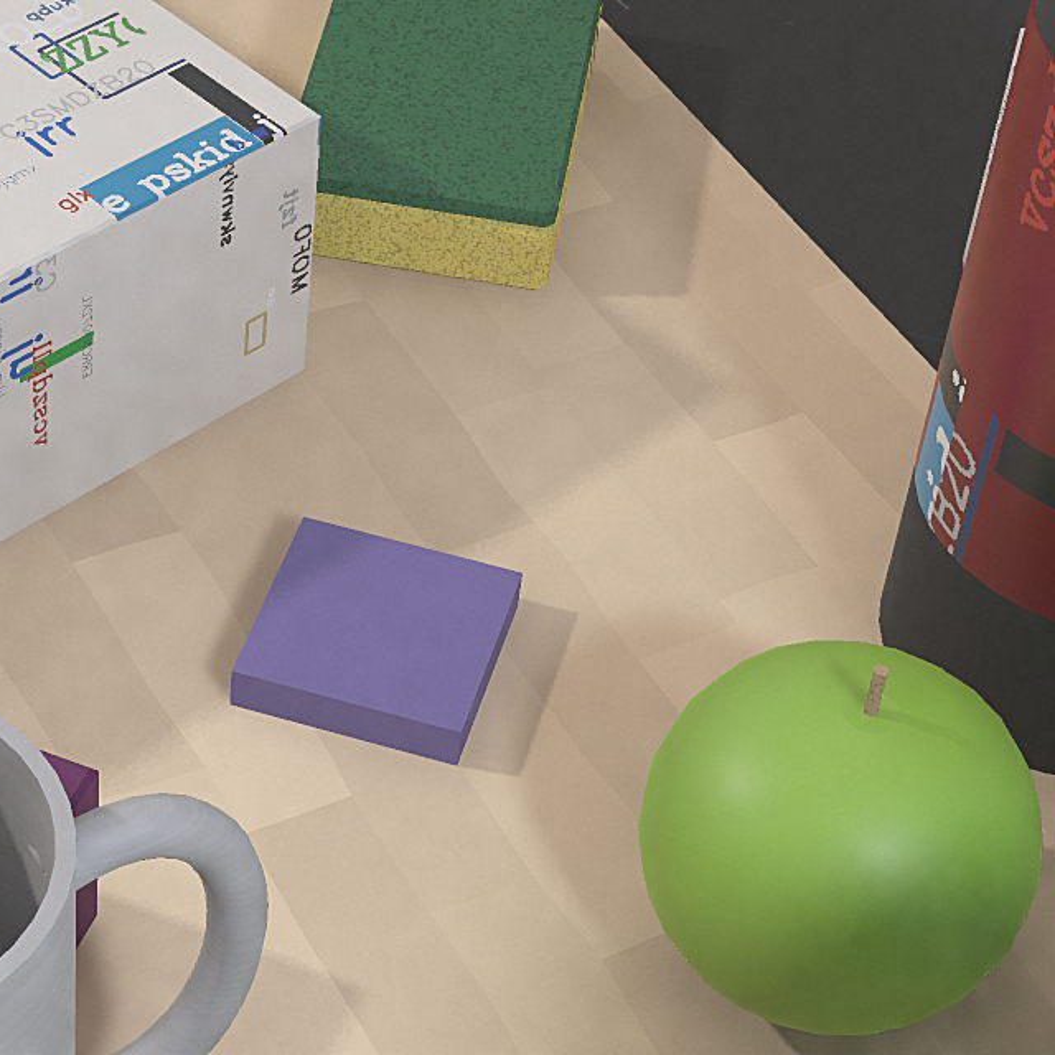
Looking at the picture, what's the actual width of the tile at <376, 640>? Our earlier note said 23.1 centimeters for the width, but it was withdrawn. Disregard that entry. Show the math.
Depth ≈ 62.7 cm
Opposite edges: (260, 607), (491, 670)
Size in the image = sqrt((491 - 260)^2 + (670 - 607)^2) = 239 px
Focal length ≈ 3170 px
Real size = depth * size in the image / focal length = 62.7 * 239 / 3170 = 4.7 cm
